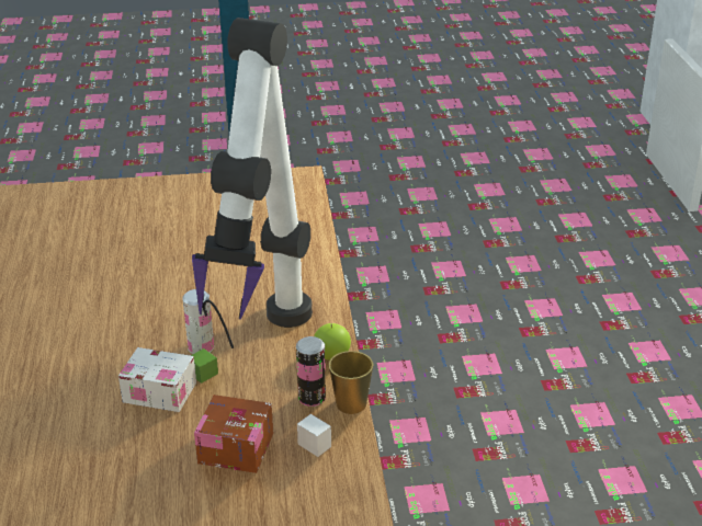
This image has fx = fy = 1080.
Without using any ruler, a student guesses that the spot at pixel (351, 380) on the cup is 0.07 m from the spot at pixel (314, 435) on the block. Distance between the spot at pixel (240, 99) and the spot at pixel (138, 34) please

About 4.4 m

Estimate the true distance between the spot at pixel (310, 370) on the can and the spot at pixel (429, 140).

About 3.03 m

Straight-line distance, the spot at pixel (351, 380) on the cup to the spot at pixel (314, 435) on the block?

About 0.13 m

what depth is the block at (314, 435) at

About 1.91 m

